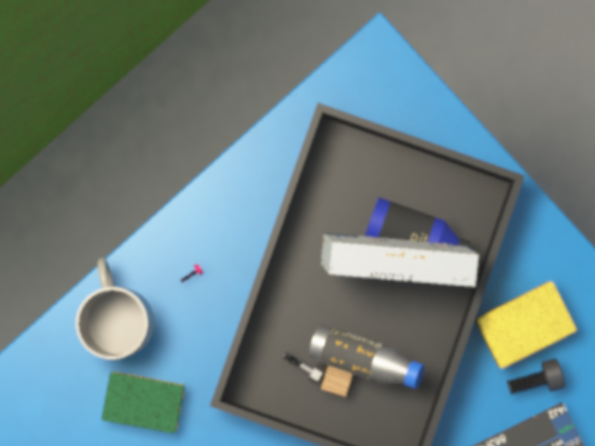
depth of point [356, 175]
I'd estimate 2.3 m.
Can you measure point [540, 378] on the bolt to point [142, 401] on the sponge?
Around 0.5 m, point to point.
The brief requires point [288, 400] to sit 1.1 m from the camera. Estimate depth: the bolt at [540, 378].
About 2.3 m.
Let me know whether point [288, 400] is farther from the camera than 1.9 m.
yes
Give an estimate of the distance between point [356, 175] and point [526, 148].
approx 0.9 m
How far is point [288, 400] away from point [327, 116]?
It comes to 0.3 m.
